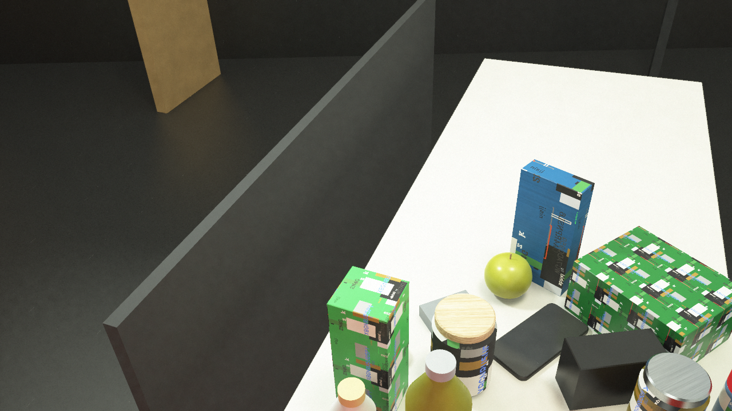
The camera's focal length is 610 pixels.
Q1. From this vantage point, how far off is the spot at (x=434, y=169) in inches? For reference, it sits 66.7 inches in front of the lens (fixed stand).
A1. 66.7 inches

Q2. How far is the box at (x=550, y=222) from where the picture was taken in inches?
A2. approximately 47.4 inches

